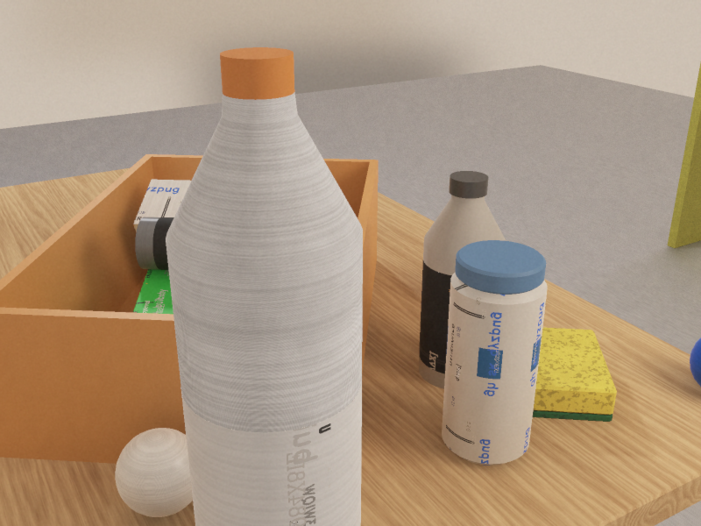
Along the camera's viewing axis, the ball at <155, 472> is 48 centimetres out.
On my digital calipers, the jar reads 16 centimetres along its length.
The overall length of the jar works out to 16 centimetres.
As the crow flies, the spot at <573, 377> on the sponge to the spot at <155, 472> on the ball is 32.7 centimetres.
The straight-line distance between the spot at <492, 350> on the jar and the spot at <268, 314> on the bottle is 23.7 centimetres.
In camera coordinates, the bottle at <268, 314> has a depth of 31.5 centimetres.
